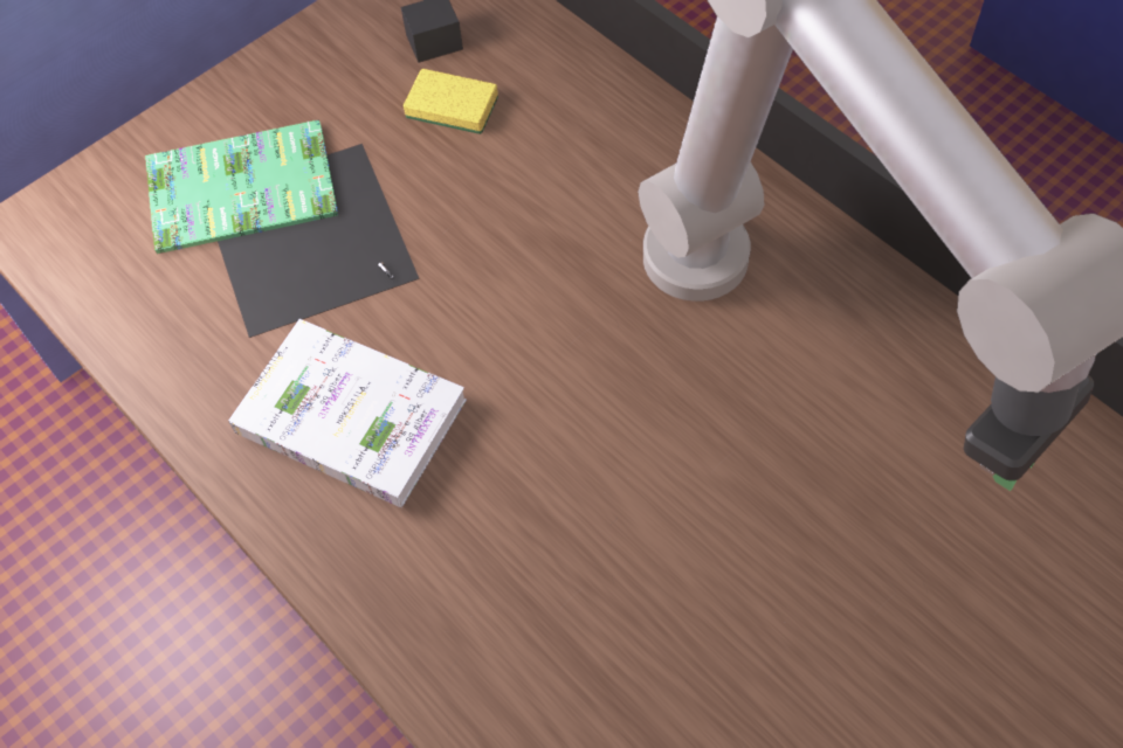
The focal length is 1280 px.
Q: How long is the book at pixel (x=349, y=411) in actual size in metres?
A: 0.24 m
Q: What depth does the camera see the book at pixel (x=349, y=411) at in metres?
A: 1.54 m
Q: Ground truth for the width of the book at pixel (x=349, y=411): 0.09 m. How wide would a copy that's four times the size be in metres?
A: 0.36 m
